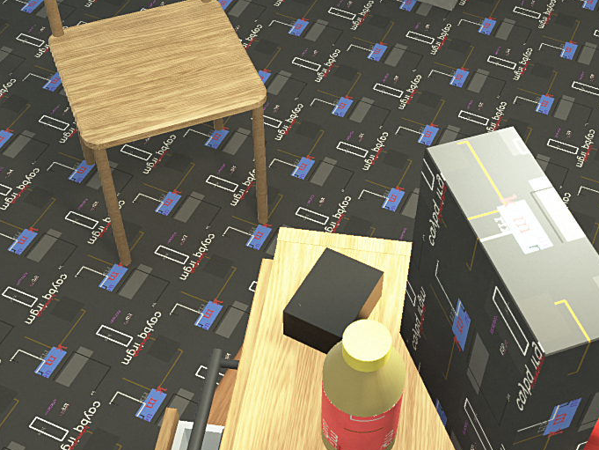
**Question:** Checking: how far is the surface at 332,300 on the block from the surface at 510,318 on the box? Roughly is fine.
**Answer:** 22 cm.

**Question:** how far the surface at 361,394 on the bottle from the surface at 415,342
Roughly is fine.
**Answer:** 11 cm.

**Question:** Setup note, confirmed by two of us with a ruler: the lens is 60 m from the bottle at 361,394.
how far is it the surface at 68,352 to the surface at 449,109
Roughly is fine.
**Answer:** 132 cm.

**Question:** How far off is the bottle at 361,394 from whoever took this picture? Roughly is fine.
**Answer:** Roughly 60 cm. The 60 m figure must have the wrong number or unit.

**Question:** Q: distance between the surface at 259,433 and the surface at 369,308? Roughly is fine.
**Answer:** 13 cm.

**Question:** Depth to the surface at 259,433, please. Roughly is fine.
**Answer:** 68 cm.

